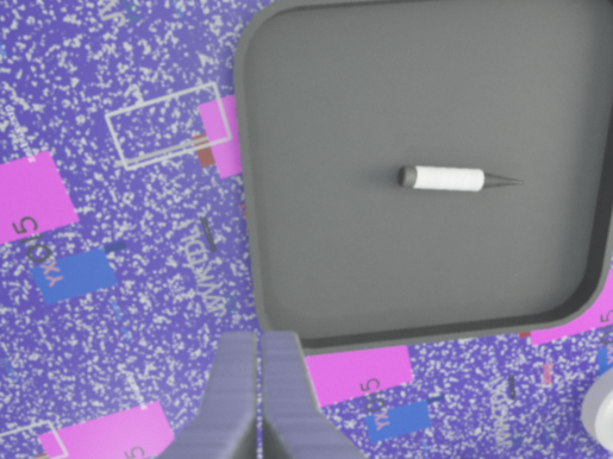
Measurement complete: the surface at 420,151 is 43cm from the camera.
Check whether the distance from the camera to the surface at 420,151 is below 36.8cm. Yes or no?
no
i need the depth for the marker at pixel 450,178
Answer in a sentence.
Relative to the camera, the marker at pixel 450,178 sits at a depth of 42.1cm.
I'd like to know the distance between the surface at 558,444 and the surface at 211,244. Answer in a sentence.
The direct distance between the surface at 558,444 and the surface at 211,244 works out to 47.2cm.
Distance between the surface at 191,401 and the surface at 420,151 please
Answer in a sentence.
Between the surface at 191,401 and the surface at 420,151, the distance is 33.5cm.
